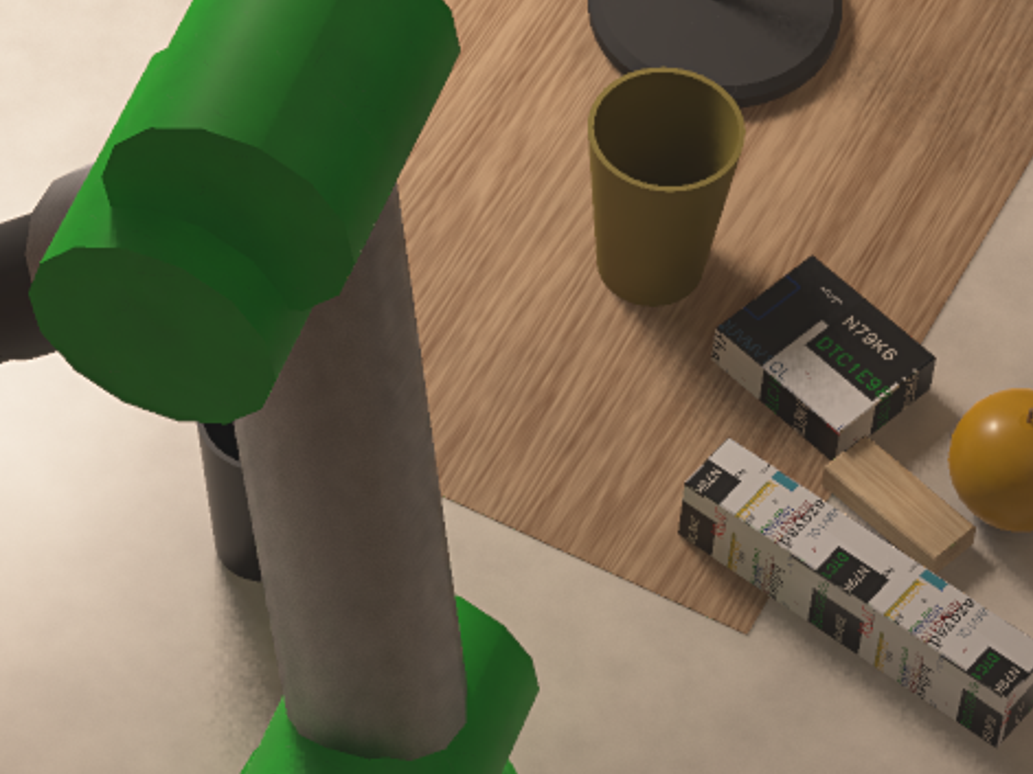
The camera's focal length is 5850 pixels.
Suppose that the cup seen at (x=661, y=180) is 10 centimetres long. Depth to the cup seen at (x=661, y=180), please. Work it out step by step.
Real size = 10.0 cm (from the question)
Endpoints: (666, 69), (666, 303)
Apparent size = 303 - 69 = 234 px
Depth = focal length * real size / apparent size = 5850 * 10.0 / 234 = 250.0 cm
